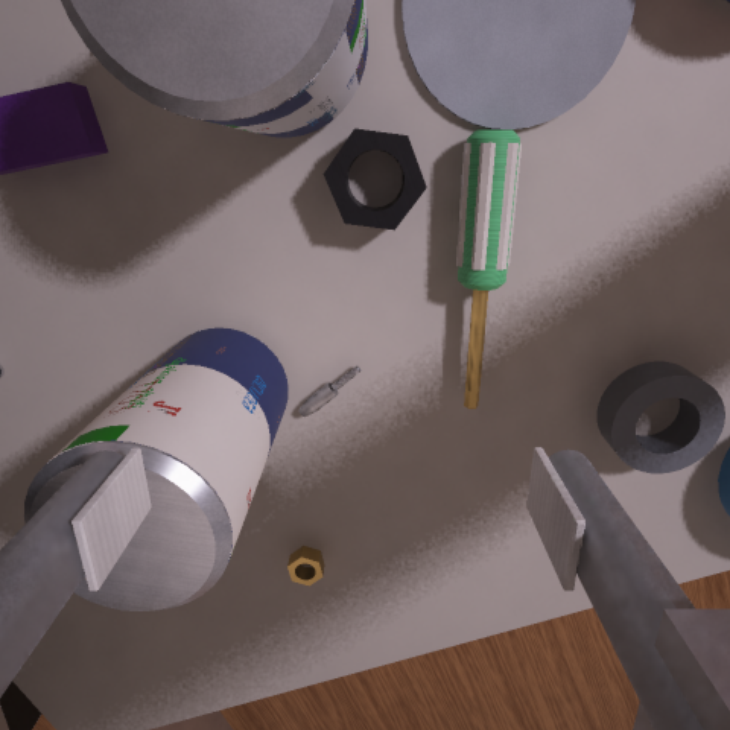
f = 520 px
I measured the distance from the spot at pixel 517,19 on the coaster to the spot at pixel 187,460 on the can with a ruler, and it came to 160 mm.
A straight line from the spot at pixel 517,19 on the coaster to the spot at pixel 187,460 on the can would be 160 mm long.
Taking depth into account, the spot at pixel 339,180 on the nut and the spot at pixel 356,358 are 68 mm apart.
